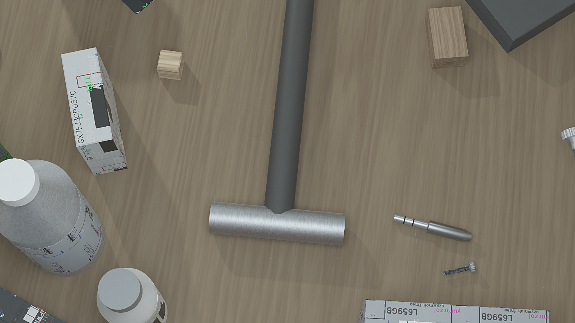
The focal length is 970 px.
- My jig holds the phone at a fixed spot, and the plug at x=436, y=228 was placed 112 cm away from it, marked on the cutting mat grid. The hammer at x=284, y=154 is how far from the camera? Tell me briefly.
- That's 112.7 cm.
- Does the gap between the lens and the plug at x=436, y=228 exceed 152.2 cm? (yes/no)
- No
